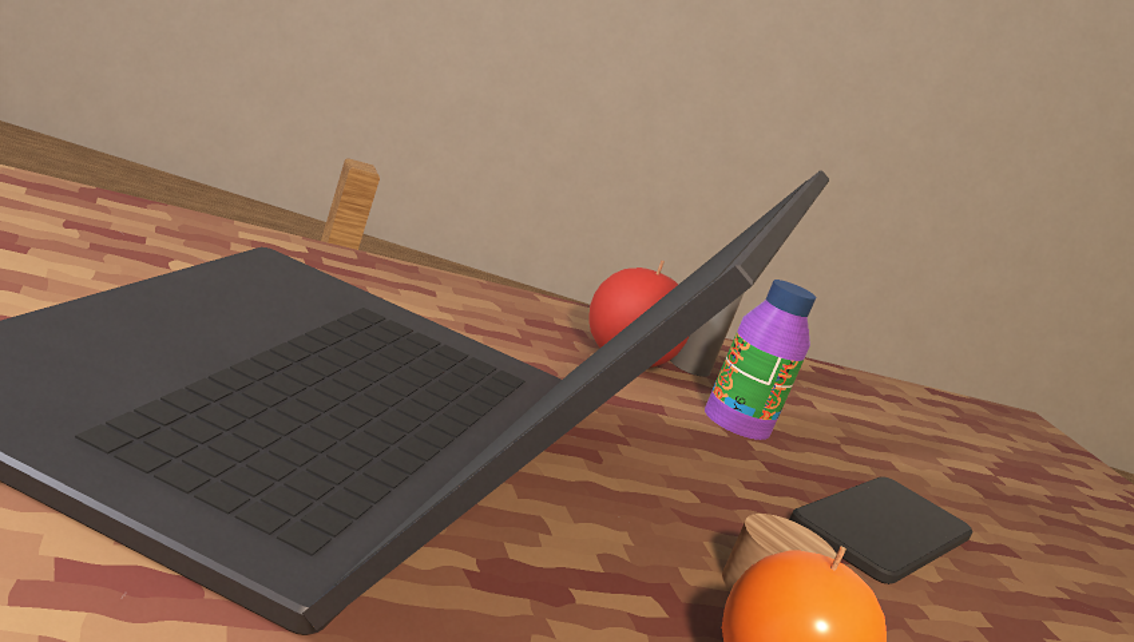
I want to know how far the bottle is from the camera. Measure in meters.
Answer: 0.764
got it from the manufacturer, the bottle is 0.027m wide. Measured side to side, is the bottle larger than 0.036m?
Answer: No.
